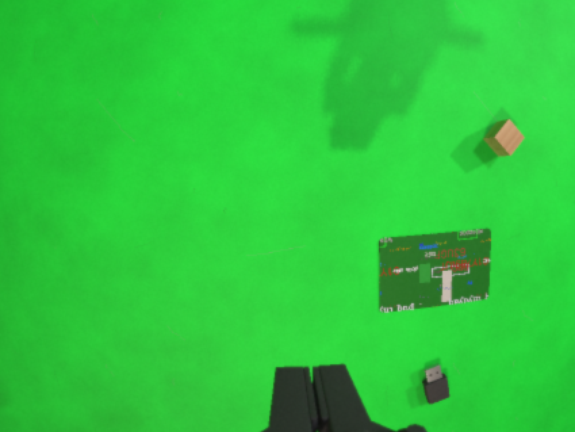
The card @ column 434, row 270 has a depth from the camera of 27 centimetres.
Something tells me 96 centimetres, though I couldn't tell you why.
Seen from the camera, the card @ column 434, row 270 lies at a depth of 27 centimetres.
